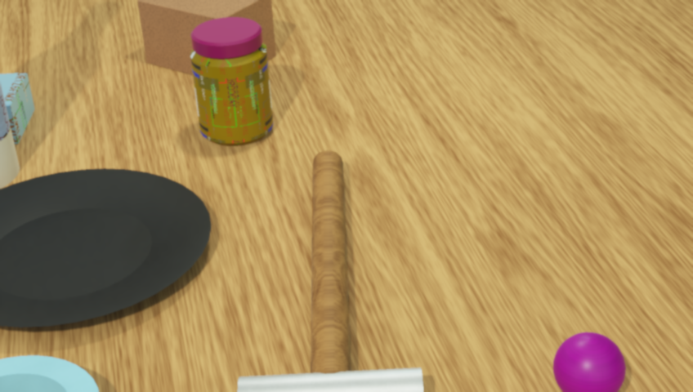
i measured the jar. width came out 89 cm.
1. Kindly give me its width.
I think there's been a mix-up: it looks like 6.3 cm, not 89 cm.
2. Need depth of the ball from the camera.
approx. 66.3 cm
